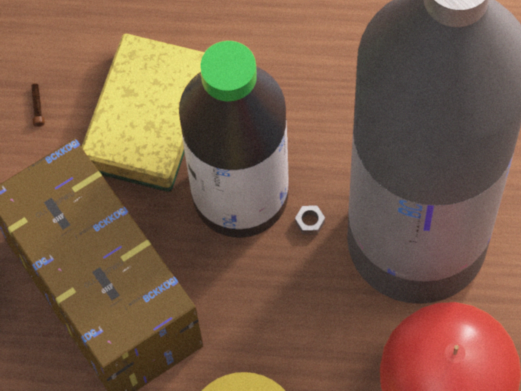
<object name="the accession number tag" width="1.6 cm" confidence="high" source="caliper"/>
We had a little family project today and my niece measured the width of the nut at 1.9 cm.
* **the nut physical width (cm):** 1.9
